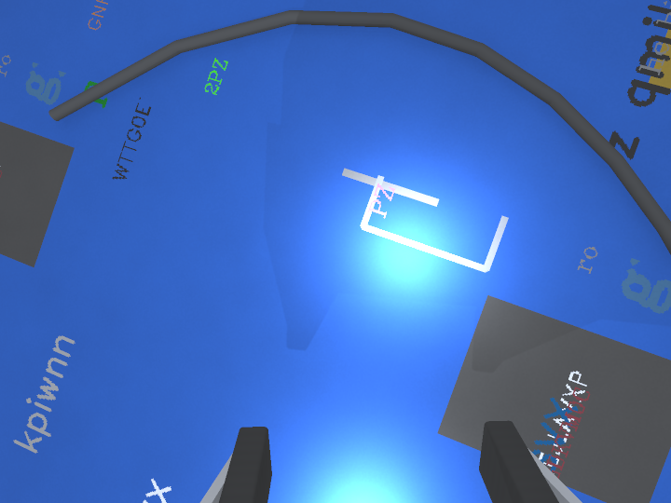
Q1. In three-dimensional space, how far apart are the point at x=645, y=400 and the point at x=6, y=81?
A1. 25.9 cm

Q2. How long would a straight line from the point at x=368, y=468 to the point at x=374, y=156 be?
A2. 10.8 cm

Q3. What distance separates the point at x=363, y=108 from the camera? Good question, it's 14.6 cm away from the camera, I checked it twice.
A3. 14.6 cm

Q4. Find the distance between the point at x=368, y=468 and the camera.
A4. 14.3 cm

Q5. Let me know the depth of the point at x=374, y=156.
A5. 14.5 cm

